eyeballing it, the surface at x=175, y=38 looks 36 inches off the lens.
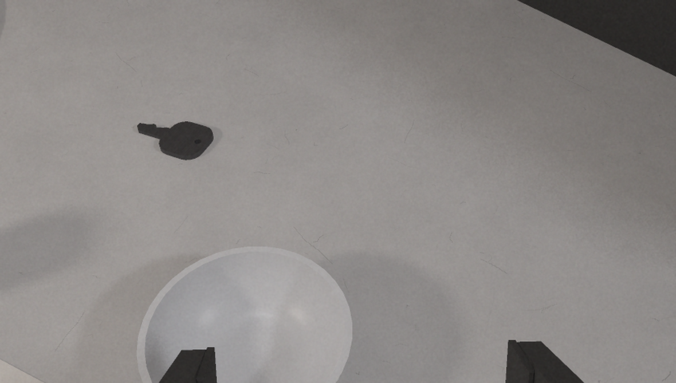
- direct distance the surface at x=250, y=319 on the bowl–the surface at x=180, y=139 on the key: 5 inches
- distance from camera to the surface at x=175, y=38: 17 inches
